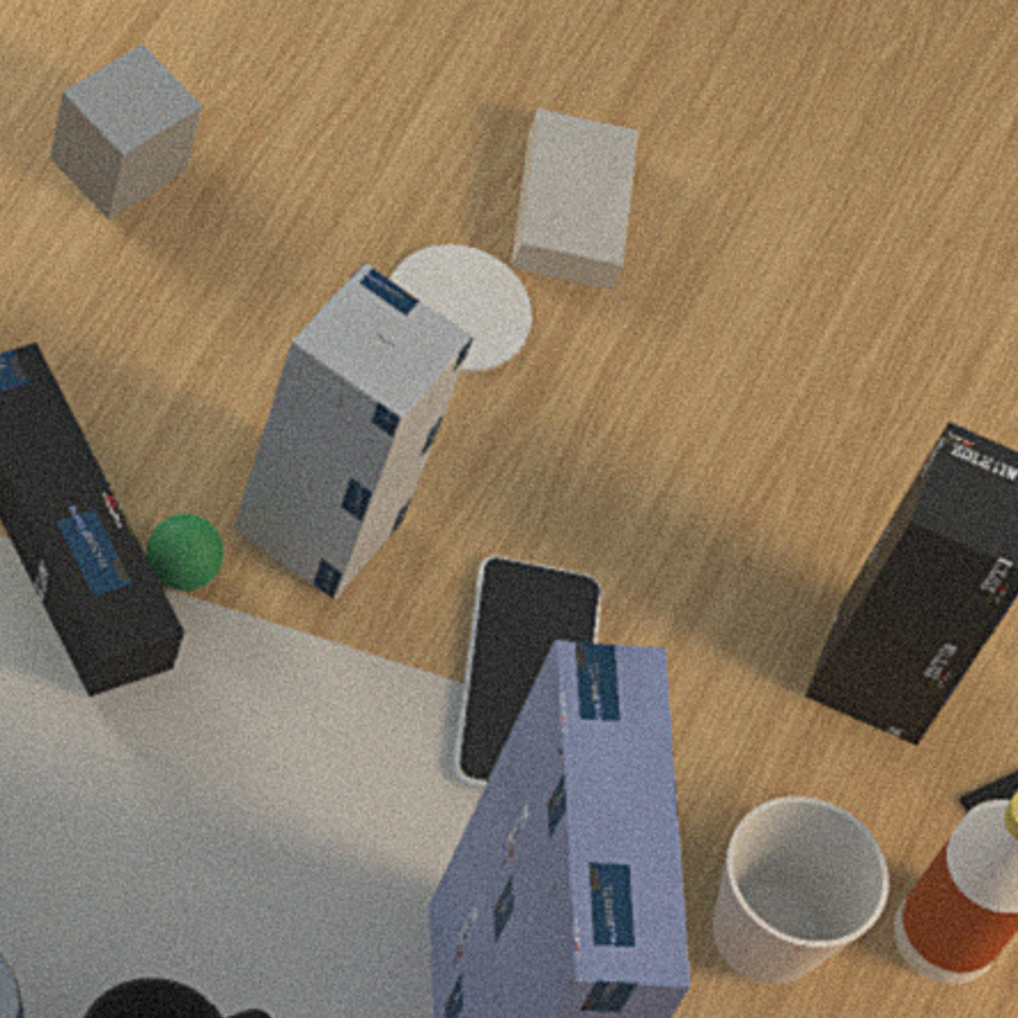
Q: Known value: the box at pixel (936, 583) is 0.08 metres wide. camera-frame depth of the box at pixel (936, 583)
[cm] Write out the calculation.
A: Real span: about 8.0 cm (as stated)
Edges: (875, 548), (999, 622)
Span in pixels = sqrt((999 - 875)^2 + (622 - 548)^2) = 144 px
Focal length: about 4030 px
Distance = focal length * real span / span in pixels = 4030 * 8.0 / 144 = 223.9 cm
